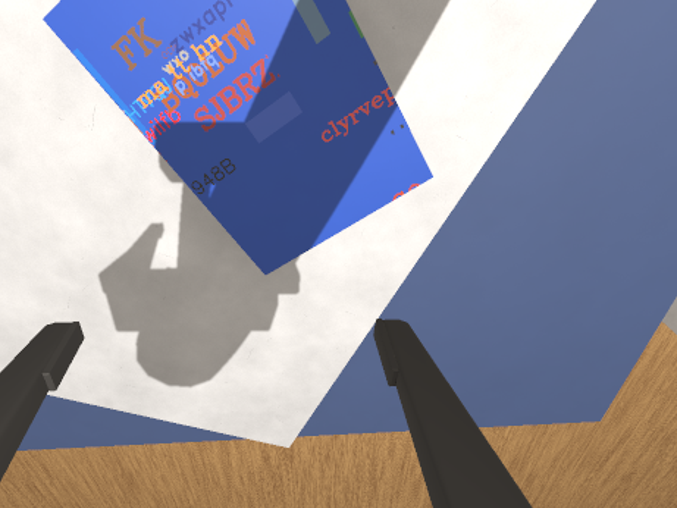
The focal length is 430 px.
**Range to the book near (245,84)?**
24 centimetres

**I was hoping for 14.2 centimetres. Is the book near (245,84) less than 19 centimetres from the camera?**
no

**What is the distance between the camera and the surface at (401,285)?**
34.8 centimetres

